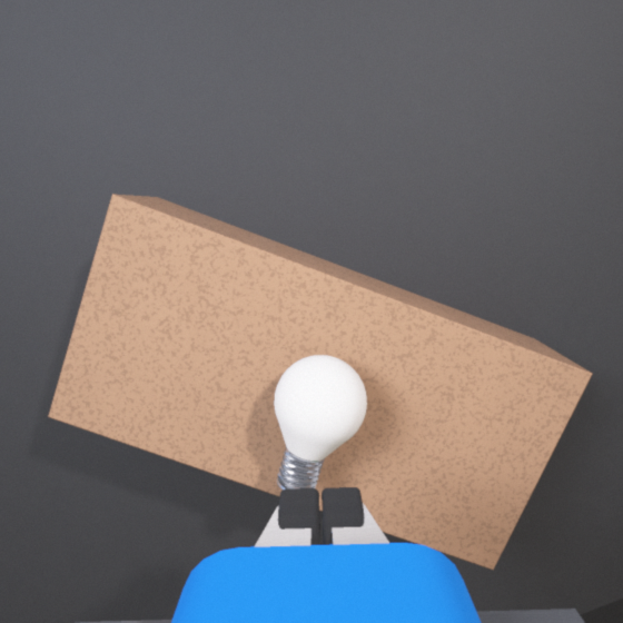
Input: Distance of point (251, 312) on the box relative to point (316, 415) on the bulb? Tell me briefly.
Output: Straight line: 56 millimetres.
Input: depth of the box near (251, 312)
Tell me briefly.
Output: 219 millimetres from the camera.
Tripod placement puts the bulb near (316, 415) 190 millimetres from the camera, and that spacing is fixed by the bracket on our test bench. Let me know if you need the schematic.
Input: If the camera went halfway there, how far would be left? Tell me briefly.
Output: Going by the figure you gave, it's 95 millimetres.
